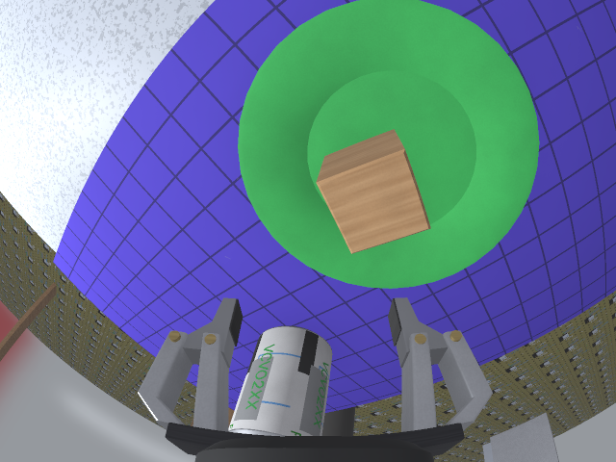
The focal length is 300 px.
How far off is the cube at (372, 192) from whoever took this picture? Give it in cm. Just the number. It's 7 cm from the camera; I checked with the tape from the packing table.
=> 7
